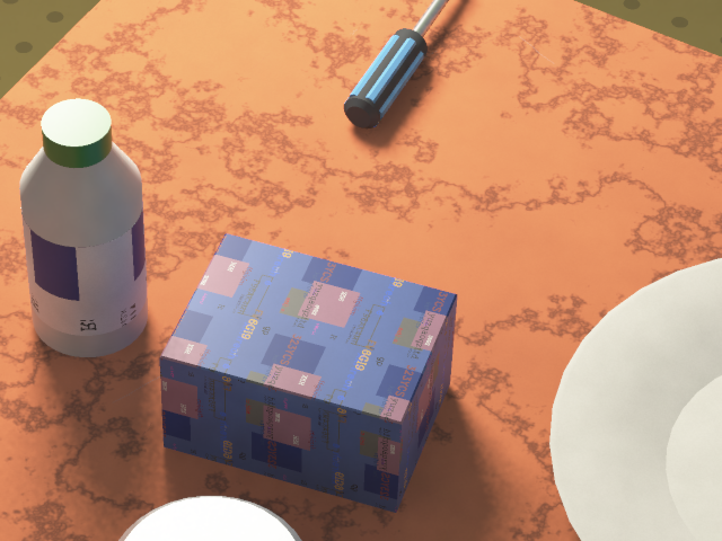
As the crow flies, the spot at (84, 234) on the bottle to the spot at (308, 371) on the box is 0.12 meters.
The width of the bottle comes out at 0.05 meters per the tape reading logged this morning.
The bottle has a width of 0.05 meters.
